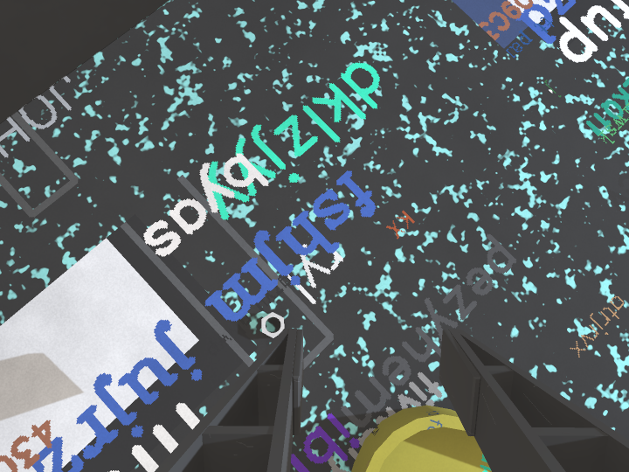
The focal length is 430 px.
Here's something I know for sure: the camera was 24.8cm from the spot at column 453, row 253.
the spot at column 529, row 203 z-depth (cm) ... 25.8
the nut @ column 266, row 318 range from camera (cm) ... 22.7
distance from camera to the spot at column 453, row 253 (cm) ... 24.8
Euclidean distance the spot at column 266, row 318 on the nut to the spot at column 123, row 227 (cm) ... 9.4
